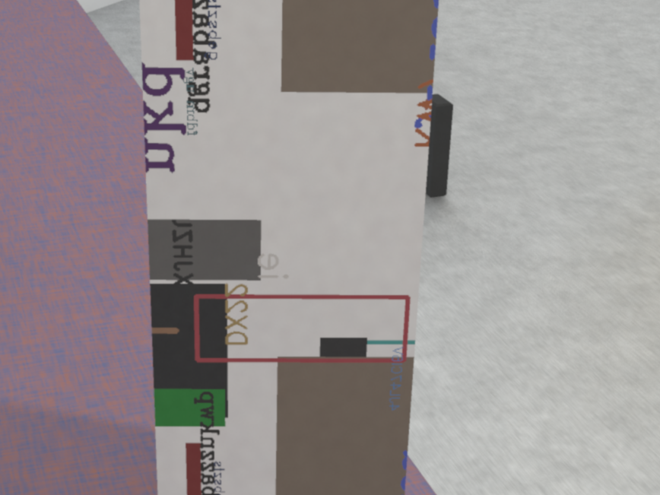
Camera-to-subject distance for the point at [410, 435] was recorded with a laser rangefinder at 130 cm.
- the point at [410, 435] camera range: 130 cm
